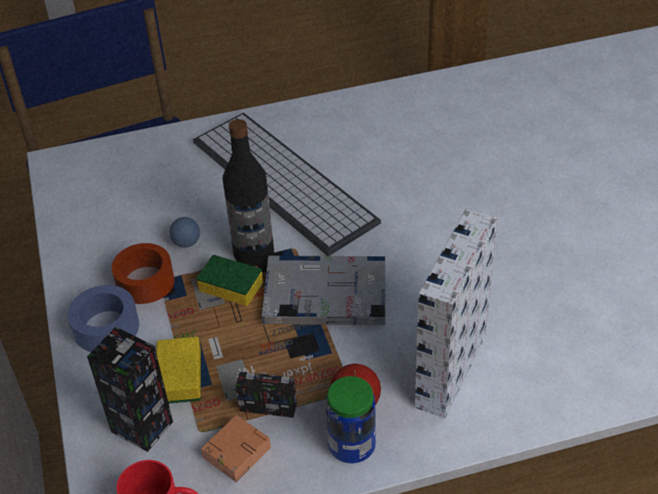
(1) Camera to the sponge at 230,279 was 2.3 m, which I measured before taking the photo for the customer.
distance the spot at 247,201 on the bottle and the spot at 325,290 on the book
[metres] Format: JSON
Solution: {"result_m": 0.25}
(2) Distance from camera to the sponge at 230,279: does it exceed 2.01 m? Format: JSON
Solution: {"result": true}
